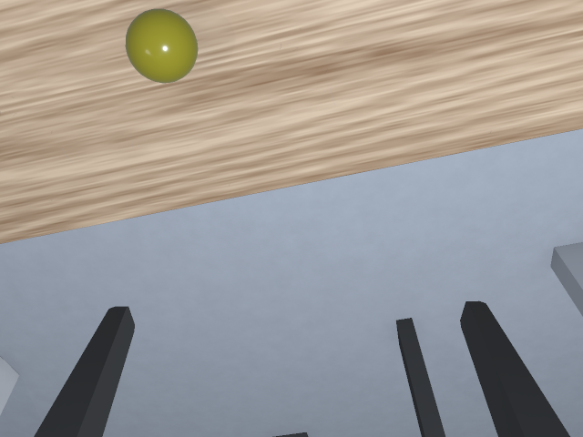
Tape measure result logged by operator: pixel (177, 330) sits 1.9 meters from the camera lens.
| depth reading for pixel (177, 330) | 1.9 meters |
